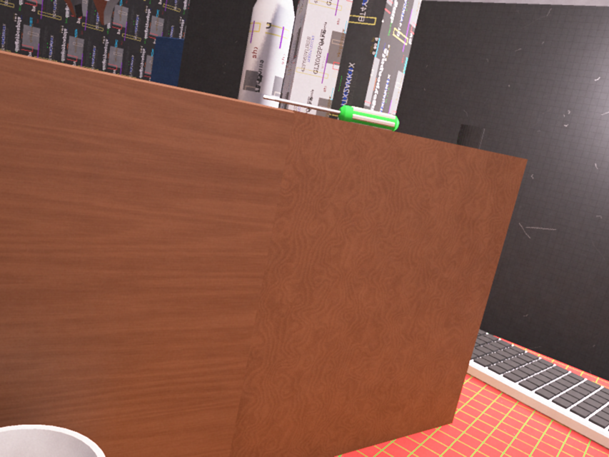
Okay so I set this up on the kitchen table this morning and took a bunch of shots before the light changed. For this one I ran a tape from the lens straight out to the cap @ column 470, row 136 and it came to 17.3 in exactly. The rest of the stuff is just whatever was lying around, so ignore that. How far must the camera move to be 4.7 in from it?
12.6 in.
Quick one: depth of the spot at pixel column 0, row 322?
9.6 in.
